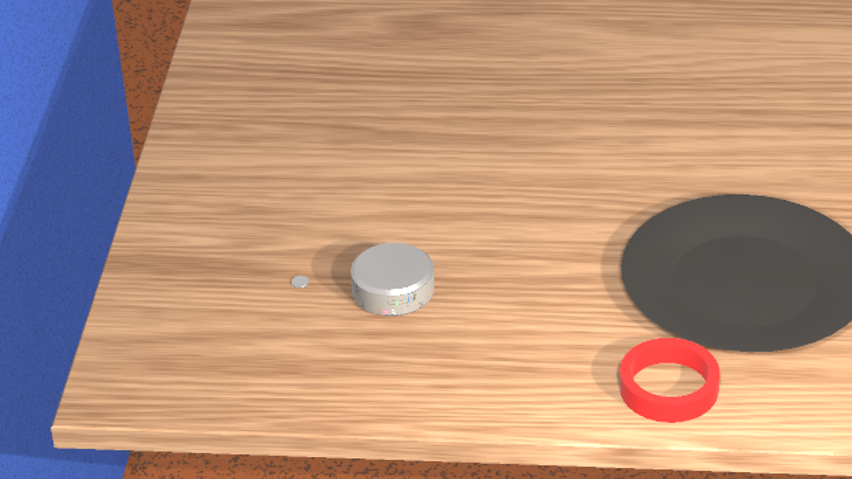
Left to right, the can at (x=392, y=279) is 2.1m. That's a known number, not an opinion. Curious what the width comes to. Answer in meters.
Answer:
I think there's been a mix-up: it looks like 0.08m, not 2.1m.
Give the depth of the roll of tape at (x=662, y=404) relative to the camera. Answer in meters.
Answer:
2.13m
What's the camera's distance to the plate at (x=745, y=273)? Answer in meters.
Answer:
2.32m
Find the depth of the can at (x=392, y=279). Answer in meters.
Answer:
2.27m
